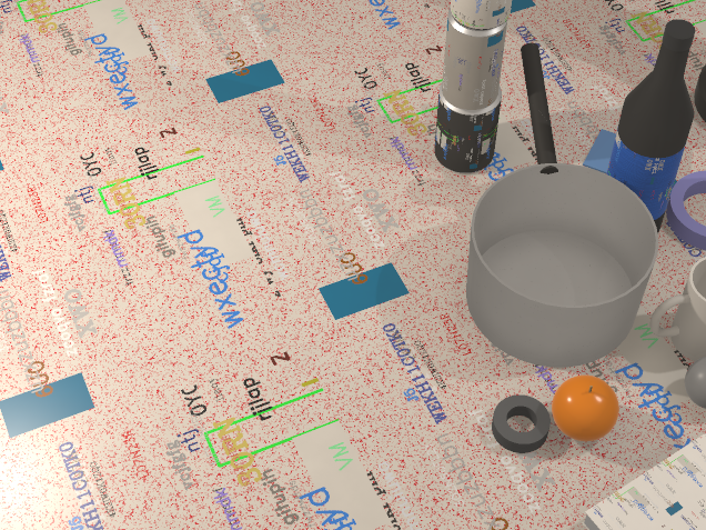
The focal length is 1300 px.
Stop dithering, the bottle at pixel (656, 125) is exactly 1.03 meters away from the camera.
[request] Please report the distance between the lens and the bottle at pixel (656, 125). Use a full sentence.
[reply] Seen from the camera, the bottle at pixel (656, 125) lies at a depth of 1.03 meters.
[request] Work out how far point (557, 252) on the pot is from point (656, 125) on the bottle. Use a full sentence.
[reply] Measured in 3D, the distance from point (557, 252) on the pot to point (656, 125) on the bottle is 0.16 meters.
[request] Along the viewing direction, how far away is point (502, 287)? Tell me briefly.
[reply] Measured from the camera, point (502, 287) is 1.01 meters away.
